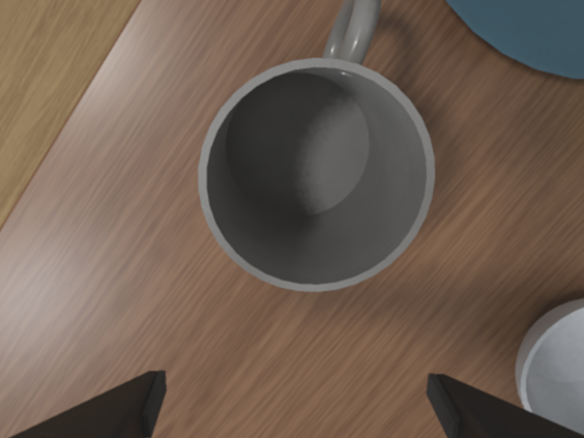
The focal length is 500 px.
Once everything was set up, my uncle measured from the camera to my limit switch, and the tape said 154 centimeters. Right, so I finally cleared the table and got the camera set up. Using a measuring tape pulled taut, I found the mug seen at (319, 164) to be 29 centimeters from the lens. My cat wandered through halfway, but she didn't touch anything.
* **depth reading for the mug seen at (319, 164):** 29 centimeters
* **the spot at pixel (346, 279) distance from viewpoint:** 19.9 centimeters
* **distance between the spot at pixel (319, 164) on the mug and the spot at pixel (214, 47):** 8.7 centimeters
